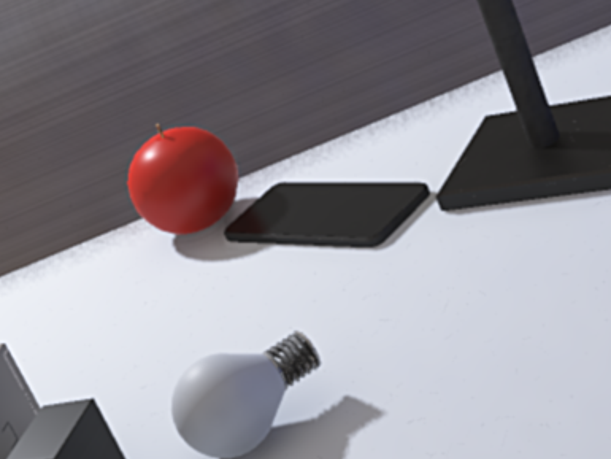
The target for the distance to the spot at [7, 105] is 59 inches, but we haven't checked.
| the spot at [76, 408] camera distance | 36.5 inches |
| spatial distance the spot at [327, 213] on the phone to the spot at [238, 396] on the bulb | 10.5 inches |
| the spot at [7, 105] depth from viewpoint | 60.8 inches |
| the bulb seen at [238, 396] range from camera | 34.8 inches |
